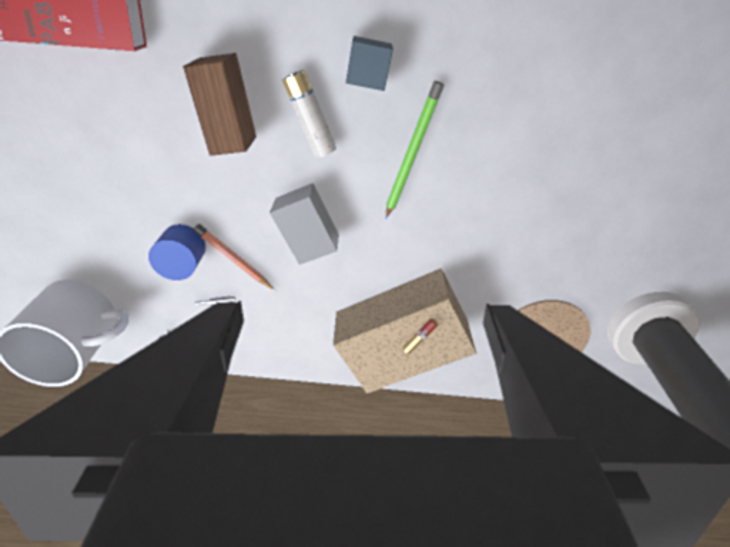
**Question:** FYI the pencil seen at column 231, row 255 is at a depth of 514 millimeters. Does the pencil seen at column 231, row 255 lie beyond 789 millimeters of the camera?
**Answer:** no

